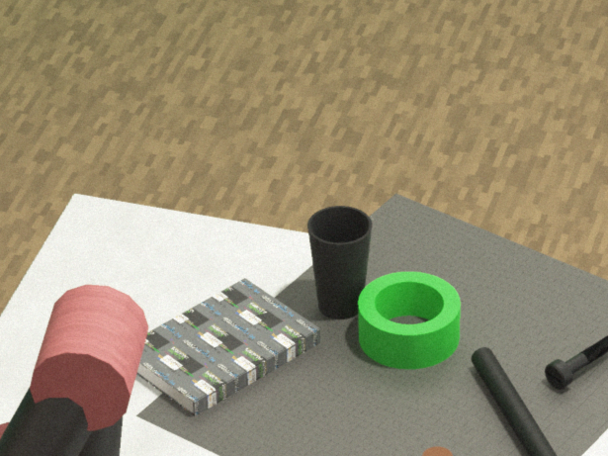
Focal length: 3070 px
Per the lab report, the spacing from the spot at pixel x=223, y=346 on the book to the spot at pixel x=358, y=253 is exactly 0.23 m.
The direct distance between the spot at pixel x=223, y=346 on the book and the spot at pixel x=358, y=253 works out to 0.23 m.
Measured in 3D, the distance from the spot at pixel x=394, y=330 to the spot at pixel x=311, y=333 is 0.13 m.
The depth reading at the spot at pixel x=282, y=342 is 4.32 m.
